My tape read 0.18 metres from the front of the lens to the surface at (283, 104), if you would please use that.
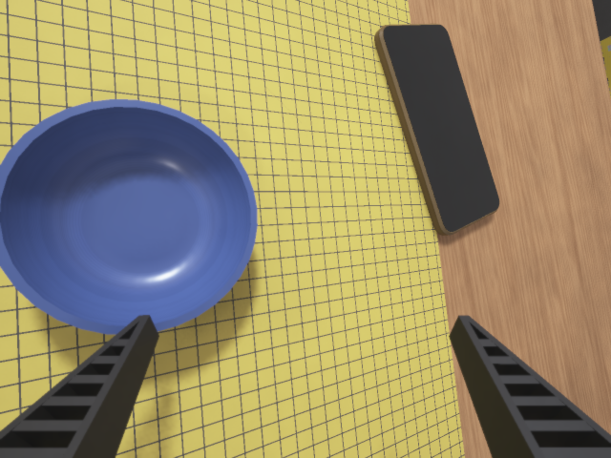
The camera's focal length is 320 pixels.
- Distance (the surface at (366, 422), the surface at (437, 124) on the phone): 0.2 metres
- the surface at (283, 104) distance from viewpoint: 0.18 metres
